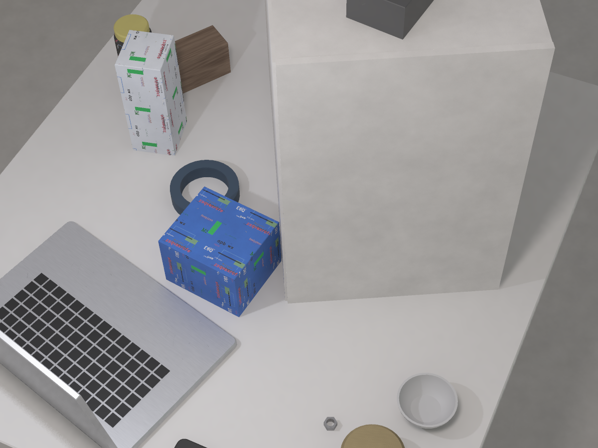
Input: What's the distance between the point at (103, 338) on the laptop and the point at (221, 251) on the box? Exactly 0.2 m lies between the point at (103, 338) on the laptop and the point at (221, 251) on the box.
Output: 0.2 m.
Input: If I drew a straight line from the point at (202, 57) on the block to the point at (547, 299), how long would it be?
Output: 1.1 m.
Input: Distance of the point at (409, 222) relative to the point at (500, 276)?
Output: 0.2 m.
